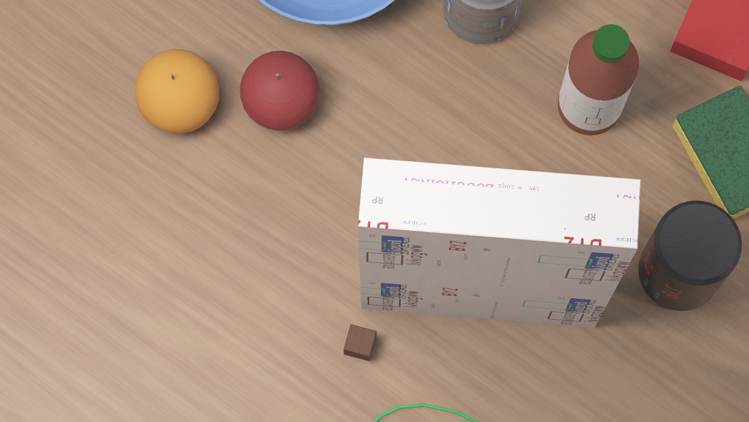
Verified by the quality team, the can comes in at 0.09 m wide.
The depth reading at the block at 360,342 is 2.07 m.
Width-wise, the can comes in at 0.09 m.
